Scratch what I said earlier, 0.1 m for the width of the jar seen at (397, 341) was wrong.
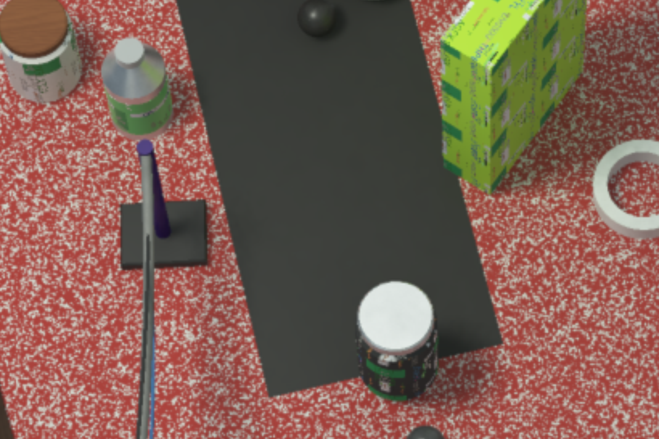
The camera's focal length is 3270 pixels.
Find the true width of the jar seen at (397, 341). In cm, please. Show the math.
Depth ≈ 325.1 cm
Opposite edges: (357, 343), (436, 339)
Size in pixels = √((436 − 357)² + (343 − 339)²) = 79 px
True size = depth × size in pixels ÷ focal length = 325.1 × 79 ÷ 3270 = 7.9 cm
